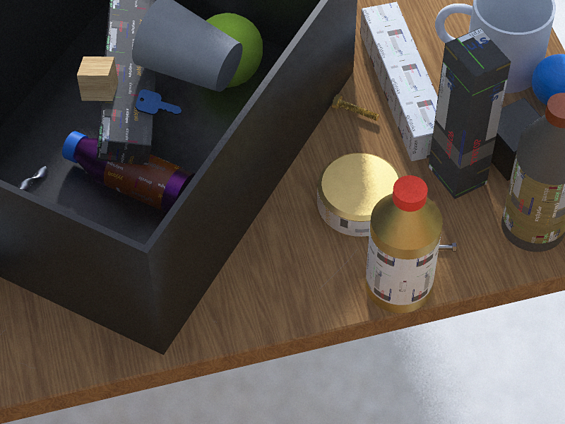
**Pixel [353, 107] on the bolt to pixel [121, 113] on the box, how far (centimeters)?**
25.8 cm.

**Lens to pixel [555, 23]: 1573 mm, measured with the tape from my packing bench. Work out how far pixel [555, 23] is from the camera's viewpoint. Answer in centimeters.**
157.3 cm.

